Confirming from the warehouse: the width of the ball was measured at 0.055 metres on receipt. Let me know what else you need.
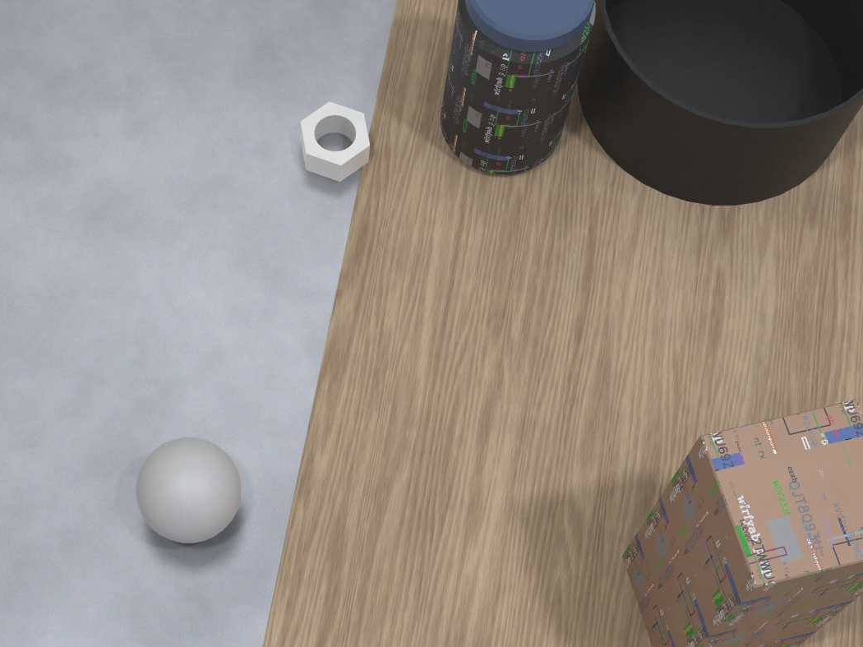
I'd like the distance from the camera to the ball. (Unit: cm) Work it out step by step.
Actual size: about 5.5 cm (from the question)
Opposite edges: (142, 466), (235, 513)
Size in the image = sqrt((235 - 142)^2 + (513 - 466)^2) = 104 px
Focal length: about 1670 px
Depth = focal length * actual size / size in the image = 1670 * 5.5 / 104 = 88.3 cm
